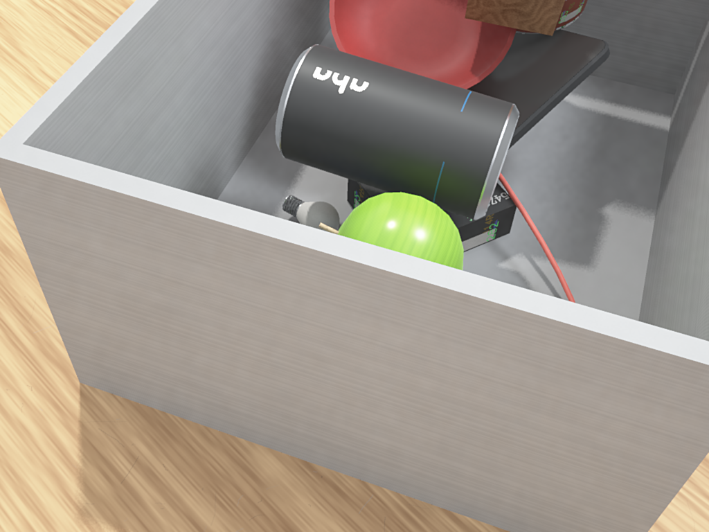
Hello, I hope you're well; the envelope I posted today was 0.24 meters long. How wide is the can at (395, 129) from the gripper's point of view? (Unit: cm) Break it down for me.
Depth ≈ 44.3 cm
Endpoints: (373, 186), (410, 73)
Size in pixels = √((410 - 373)² + (186 - 73)²) = 119 px
Focal length ≈ 820 px
True size = depth × size in pixels / focal length = 44.3 × 119 / 820 = 6.4 cm
